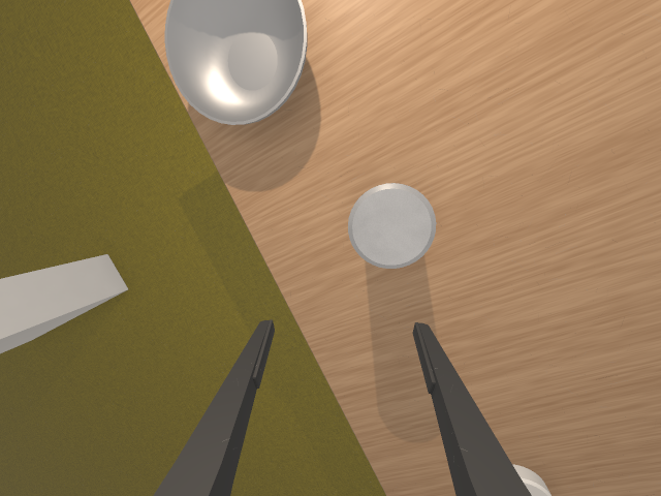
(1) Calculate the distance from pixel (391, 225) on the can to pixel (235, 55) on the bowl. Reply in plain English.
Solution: approx 28.2cm
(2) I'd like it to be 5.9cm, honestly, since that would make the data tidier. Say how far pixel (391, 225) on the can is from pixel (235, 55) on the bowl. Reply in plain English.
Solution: About 28.2cm apart.
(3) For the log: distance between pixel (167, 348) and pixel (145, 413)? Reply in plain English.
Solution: approx 47.8cm
